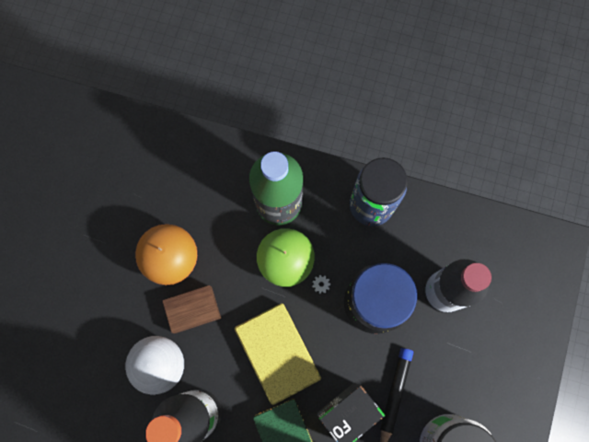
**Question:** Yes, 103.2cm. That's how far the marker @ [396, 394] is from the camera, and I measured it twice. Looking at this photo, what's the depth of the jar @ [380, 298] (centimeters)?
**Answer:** Depth: 95.4cm.

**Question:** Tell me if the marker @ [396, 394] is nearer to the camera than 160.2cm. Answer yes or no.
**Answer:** yes

